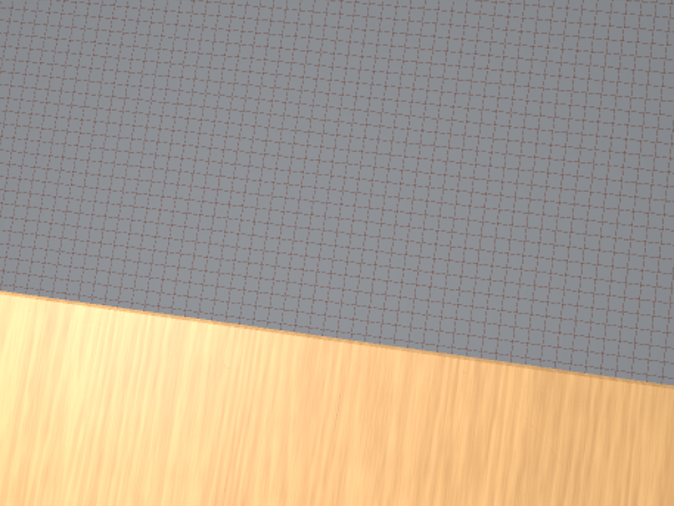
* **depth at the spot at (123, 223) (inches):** 56.2
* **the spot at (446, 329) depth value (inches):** 54.3
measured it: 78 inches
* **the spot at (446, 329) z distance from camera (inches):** 78
